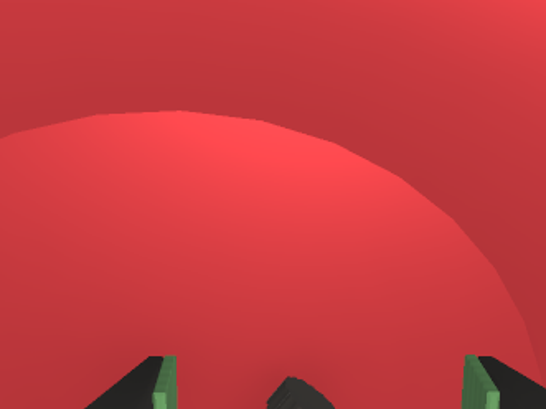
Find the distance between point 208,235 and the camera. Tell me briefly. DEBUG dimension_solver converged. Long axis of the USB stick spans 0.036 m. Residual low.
Along the camera's viewing axis, point 208,235 is 0.129 m out.

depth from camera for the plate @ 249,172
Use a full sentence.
The camera sees the plate @ 249,172 at a depth of 0.126 m.

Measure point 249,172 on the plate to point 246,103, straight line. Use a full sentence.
Measured in 3D, the distance from point 249,172 on the plate to point 246,103 is 0.012 m.

